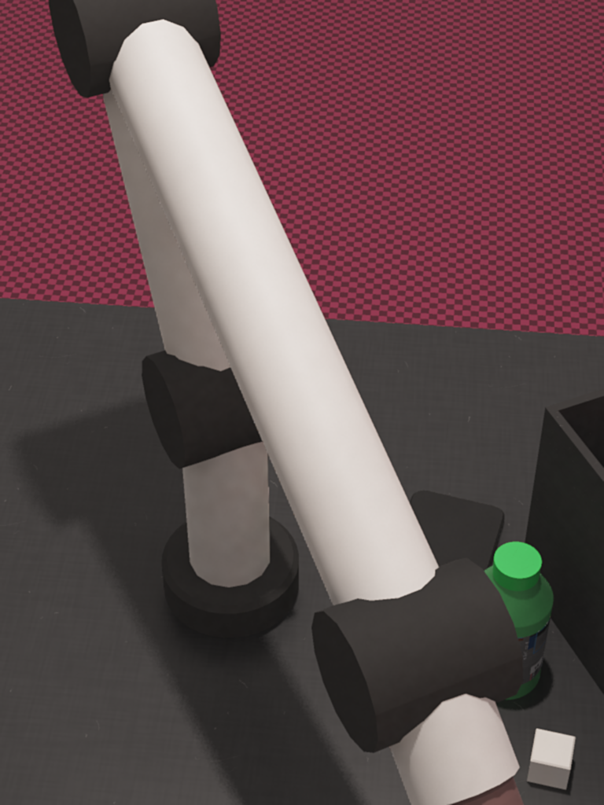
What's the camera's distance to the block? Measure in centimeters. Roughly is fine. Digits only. 99
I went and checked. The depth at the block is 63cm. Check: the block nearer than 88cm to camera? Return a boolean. True
